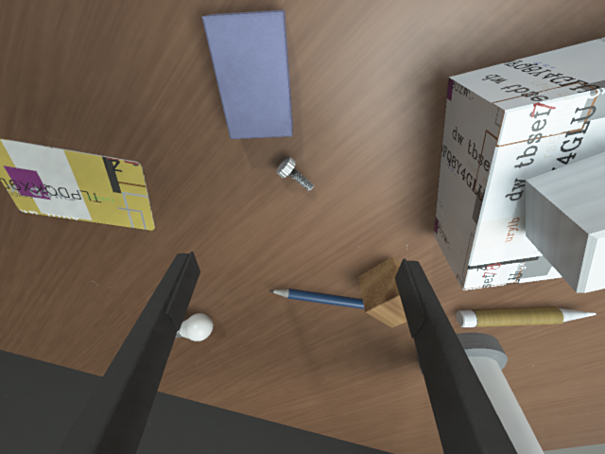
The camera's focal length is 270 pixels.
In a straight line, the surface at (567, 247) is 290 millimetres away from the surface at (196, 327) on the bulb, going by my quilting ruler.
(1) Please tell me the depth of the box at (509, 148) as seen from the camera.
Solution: 113 millimetres
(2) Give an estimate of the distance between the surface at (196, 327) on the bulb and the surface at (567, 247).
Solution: 290 millimetres
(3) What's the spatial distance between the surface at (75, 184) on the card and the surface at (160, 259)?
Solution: 85 millimetres
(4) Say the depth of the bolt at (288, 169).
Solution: 167 millimetres
